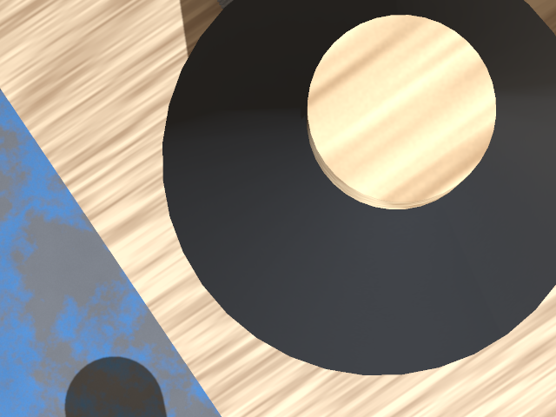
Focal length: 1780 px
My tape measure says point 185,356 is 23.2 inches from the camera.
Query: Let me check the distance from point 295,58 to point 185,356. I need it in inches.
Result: 11.1 inches
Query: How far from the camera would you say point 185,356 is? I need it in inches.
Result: 23.2 inches
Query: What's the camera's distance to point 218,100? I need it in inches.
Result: 13.4 inches
